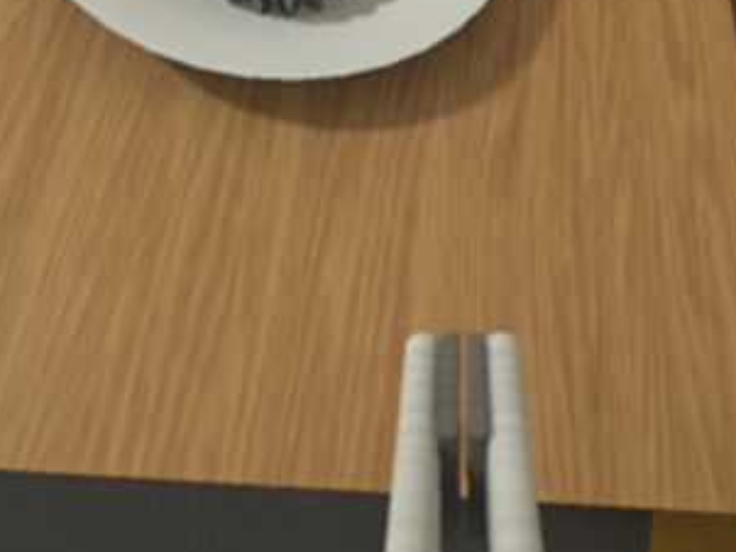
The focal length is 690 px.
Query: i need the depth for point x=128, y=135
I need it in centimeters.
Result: 19.5
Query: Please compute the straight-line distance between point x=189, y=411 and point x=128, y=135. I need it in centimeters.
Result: 7.8
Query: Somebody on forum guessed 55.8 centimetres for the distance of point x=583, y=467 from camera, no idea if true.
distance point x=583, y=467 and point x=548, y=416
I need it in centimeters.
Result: 1.4
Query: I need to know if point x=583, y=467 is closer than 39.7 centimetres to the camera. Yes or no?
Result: Yes.
